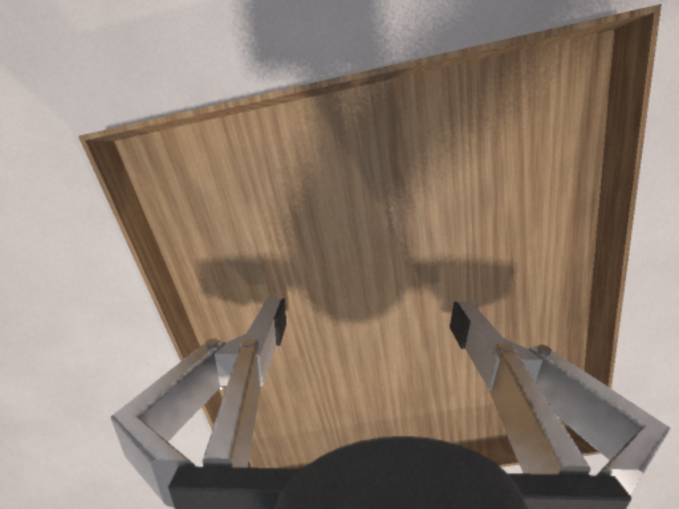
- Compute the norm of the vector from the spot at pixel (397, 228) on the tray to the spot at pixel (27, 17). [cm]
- 19.3 centimetres
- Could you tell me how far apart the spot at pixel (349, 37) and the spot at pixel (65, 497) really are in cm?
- 37.7 centimetres
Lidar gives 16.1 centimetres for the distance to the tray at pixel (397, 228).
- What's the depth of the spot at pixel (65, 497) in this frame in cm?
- 23.7 centimetres
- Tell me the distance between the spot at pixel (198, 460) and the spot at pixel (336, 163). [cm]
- 23.4 centimetres
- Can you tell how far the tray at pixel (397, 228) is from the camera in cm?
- 16.1 centimetres
